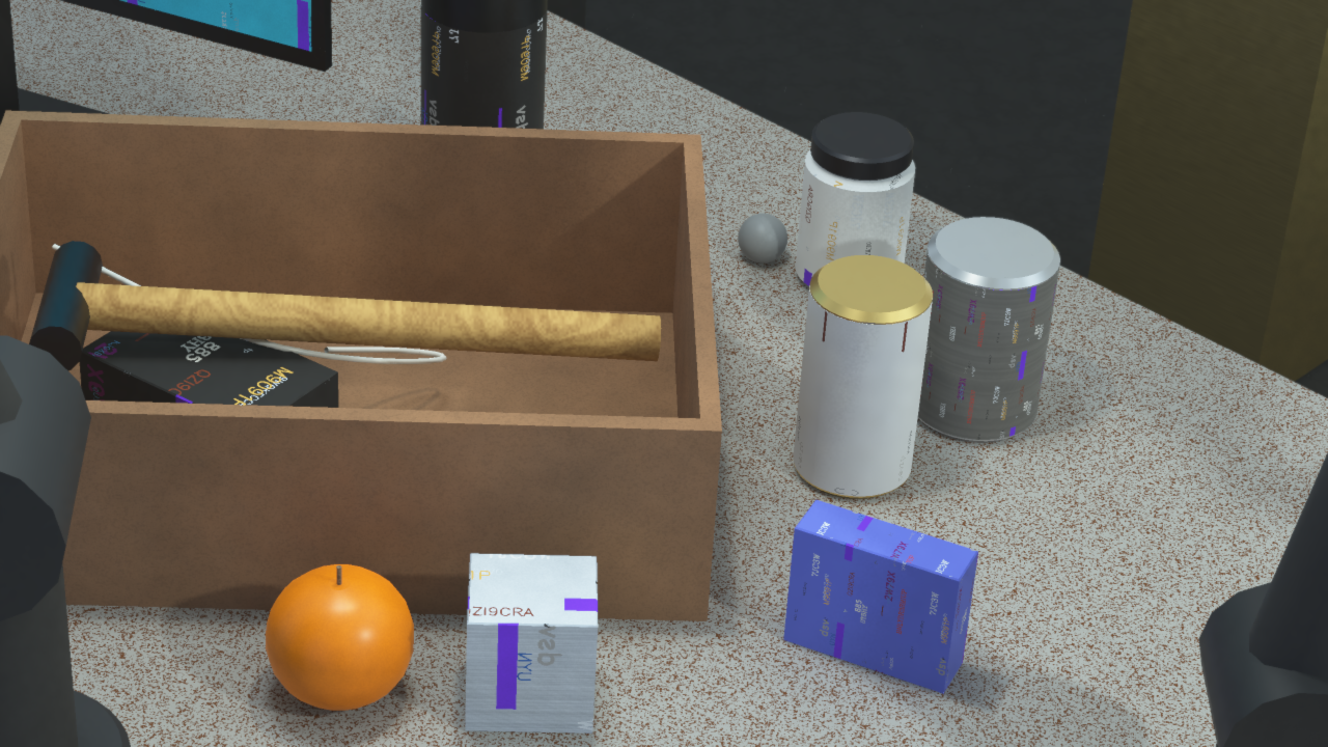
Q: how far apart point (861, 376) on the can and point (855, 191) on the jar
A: 20 cm
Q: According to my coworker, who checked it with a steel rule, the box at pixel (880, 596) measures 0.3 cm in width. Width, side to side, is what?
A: That 0.3 cm doesn't fit this picture. I'd estimate 9 cm.
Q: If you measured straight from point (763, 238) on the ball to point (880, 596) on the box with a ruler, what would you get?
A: 38 cm
